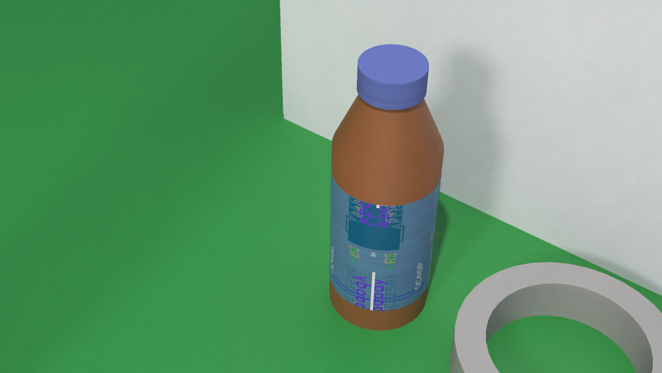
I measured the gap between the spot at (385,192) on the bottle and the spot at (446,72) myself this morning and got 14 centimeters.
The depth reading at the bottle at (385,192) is 47.4 centimeters.
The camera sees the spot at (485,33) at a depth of 54.6 centimeters.
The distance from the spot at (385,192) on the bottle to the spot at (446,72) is 14 centimeters.
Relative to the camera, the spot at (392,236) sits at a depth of 49.6 centimeters.
